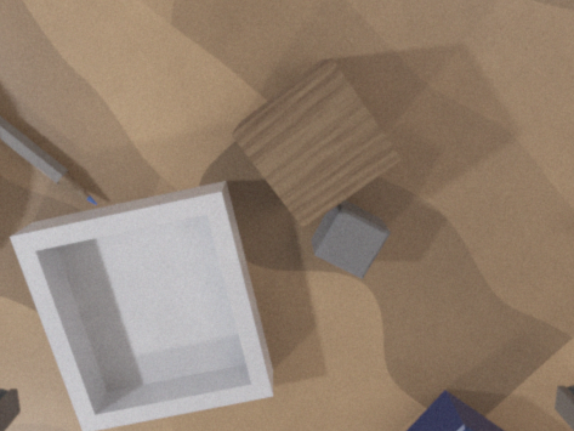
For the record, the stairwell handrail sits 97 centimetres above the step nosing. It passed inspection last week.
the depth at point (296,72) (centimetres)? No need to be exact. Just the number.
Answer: 20
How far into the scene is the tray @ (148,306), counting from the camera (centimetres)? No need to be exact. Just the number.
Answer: 23
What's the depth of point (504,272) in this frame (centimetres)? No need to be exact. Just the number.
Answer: 23
